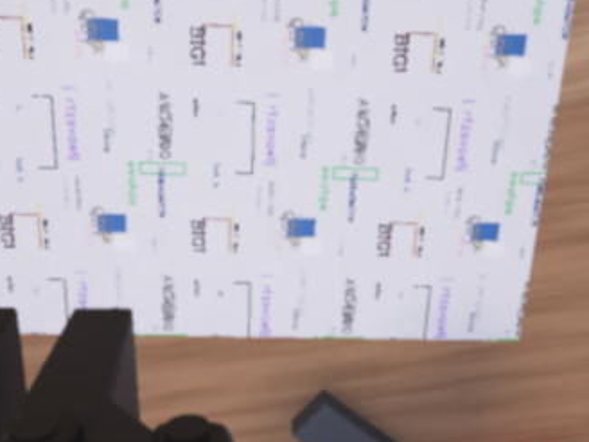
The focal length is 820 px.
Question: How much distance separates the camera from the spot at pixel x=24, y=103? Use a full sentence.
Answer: The spot at pixel x=24, y=103 is at a depth of 0.368 m.

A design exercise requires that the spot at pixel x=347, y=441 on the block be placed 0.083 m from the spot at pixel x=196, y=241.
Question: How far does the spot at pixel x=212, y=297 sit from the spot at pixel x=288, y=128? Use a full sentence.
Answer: The 3D distance between the spot at pixel x=288, y=128 and the spot at pixel x=212, y=297 comes to 0.093 m.

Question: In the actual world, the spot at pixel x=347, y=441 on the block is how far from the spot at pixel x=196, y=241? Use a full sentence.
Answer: The straight-line distance between the spot at pixel x=347, y=441 on the block and the spot at pixel x=196, y=241 is 0.13 m.

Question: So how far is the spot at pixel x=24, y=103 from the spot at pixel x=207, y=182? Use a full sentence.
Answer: Measured in 3D, the distance from the spot at pixel x=24, y=103 to the spot at pixel x=207, y=182 is 0.088 m.

